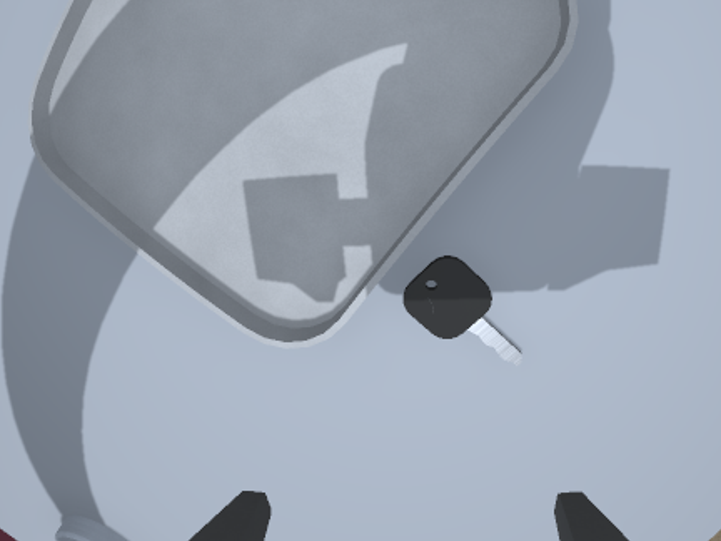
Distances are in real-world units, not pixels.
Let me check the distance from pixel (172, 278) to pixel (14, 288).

120 mm

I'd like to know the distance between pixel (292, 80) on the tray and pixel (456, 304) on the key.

96 mm

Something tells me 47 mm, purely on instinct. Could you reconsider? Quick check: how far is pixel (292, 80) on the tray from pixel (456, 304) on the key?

96 mm

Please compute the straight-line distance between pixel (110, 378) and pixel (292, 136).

154 mm

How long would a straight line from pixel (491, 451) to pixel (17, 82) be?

272 mm

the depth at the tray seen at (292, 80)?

143 mm

